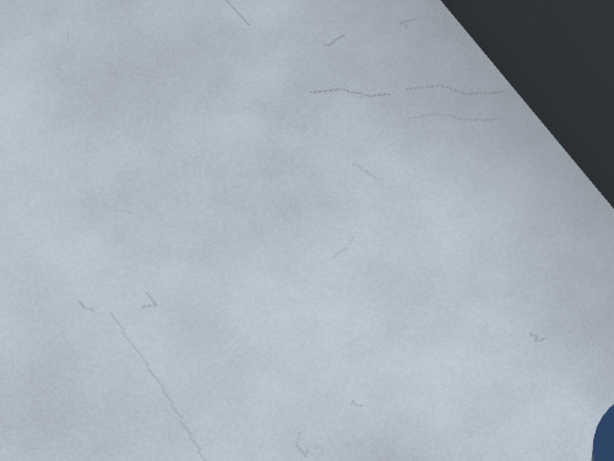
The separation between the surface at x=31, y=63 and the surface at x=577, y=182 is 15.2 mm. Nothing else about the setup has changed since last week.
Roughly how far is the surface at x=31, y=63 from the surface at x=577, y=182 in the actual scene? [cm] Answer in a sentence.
That 15.2 mm doesn't fit this picture. I'd estimate 15.2 centimetres.
